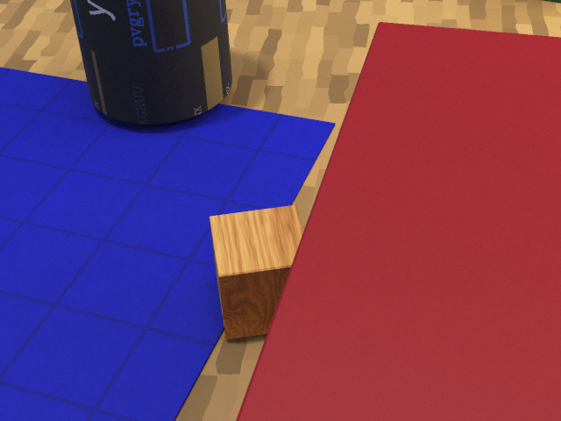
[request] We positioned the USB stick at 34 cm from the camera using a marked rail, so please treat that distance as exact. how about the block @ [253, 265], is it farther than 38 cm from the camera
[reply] No.
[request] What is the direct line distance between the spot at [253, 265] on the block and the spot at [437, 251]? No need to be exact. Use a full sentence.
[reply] A straight line from the spot at [253, 265] on the block to the spot at [437, 251] would be 10 cm long.
